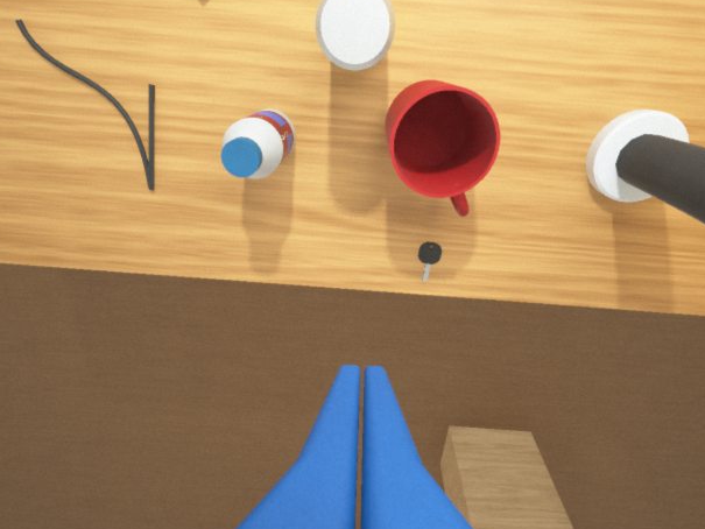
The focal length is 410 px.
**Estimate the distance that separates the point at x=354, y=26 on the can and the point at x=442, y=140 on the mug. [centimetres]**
18.2

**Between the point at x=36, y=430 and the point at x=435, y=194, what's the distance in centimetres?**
238

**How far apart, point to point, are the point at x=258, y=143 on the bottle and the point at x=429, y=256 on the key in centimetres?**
24

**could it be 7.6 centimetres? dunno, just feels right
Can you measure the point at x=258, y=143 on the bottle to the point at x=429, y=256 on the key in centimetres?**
24

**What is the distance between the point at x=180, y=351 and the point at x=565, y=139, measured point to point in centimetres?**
166.1

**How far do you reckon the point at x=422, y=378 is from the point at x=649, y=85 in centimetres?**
148.1

